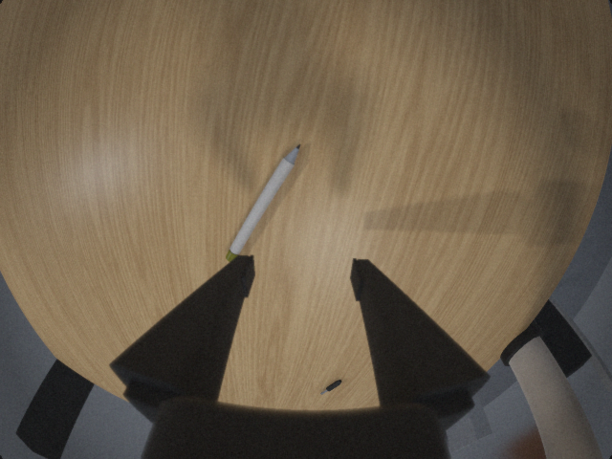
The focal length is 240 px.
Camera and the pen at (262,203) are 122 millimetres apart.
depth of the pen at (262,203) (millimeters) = 122
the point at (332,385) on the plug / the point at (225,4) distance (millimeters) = 325
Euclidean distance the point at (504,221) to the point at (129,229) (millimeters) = 273
